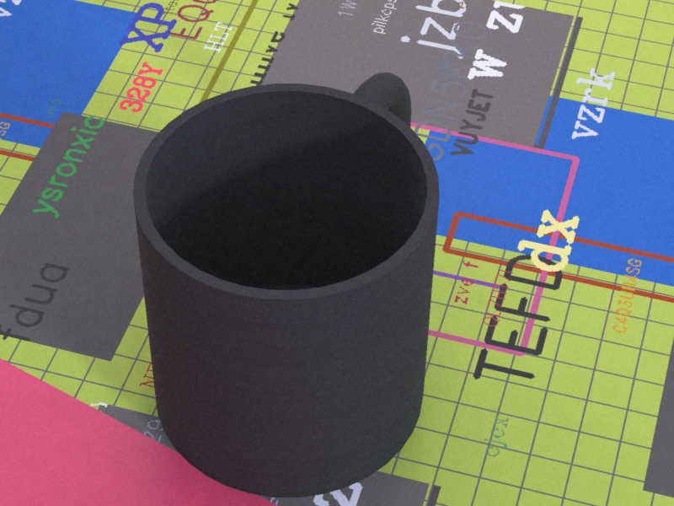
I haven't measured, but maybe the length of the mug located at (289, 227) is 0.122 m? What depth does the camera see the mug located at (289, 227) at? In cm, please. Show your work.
Actual span ≈ 11.0 cm
Edges: (274, 83), (319, 494)
Apparent span = √((319 − 274)² + (494 − 83)²) = 413 px
Focal length ≈ 1660 px
Depth = focal length × actual span ÷ apparent span = 1660 × 11.0 ÷ 413 = 44.2 cm
